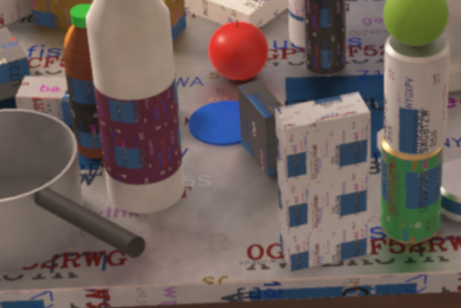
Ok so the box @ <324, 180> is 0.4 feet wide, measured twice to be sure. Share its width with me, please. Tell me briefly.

0.4 feet, going by the figure you gave.

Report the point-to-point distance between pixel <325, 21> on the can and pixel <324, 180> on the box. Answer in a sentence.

It comes to 1.5 feet.

